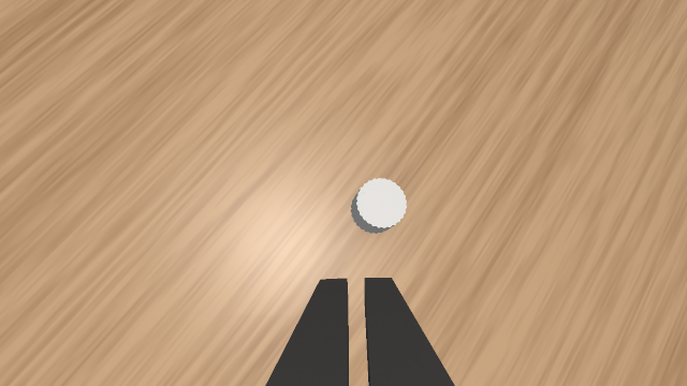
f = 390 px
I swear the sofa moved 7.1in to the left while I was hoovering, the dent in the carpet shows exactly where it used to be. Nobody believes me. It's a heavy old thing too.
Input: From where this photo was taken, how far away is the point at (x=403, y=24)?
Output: The camera is 6.3in from the point at (x=403, y=24).
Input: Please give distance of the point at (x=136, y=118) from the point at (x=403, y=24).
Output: roughly 4.2in
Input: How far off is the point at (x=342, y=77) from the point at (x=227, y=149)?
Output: 2in
